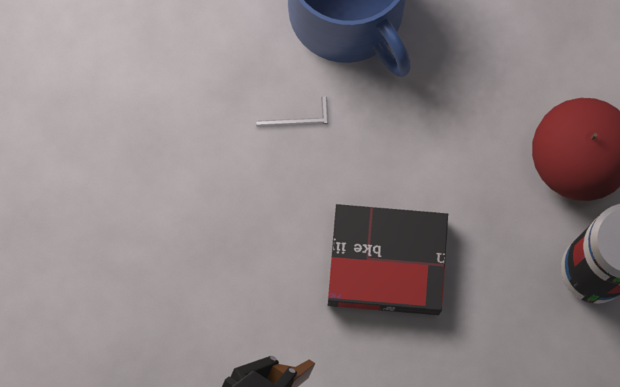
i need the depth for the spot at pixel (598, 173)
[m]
1.136m
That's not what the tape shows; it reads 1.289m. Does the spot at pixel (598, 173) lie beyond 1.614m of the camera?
no
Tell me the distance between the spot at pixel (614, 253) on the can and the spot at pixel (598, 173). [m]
0.112m
